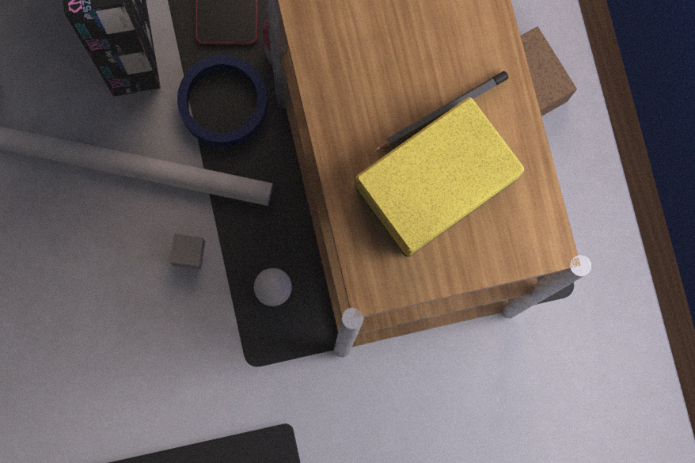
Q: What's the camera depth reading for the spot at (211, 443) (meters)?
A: 1.356 m or so.
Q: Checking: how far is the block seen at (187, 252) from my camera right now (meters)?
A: It's roughly 1.368 m from the lens.
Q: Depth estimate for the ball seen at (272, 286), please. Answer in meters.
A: Estimated at 1.354 m.
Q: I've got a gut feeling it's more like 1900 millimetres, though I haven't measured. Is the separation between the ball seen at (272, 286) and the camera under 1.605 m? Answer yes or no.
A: yes
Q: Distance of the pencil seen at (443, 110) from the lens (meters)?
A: 1.03 m from the camera.
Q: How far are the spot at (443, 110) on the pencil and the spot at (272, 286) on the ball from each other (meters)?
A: Looks like 0.39 m.
